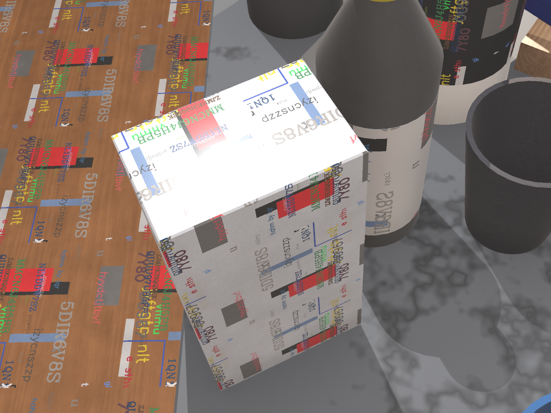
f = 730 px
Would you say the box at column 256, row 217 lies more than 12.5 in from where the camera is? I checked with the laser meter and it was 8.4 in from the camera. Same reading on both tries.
no

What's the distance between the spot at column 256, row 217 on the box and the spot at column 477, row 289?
roughly 5.7 in

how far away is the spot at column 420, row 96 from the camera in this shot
roughly 10.1 in

